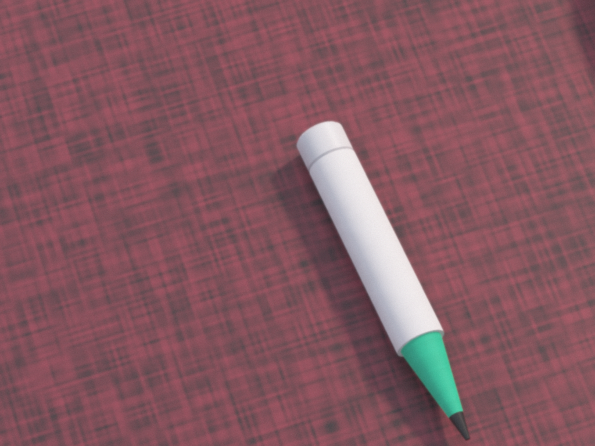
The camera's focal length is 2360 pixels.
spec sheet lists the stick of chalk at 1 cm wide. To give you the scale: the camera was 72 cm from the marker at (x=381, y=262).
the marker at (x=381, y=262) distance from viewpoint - 72 cm.
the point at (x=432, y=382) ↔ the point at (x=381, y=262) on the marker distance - 4 cm.
